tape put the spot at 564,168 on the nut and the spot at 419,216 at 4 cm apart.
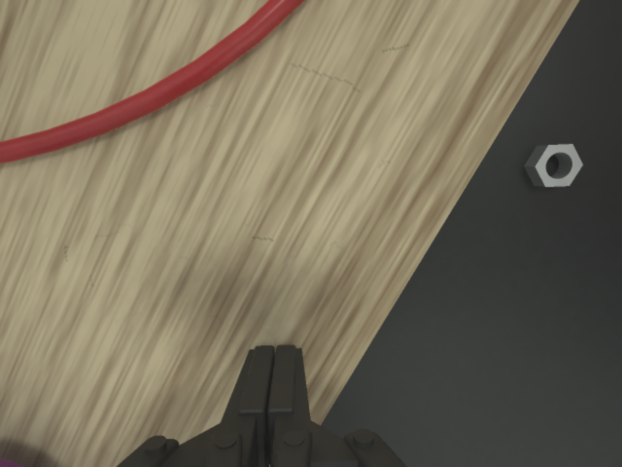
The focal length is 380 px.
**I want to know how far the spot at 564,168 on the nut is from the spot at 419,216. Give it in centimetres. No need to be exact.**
4 cm.

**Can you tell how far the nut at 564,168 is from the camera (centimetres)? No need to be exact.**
10 cm.

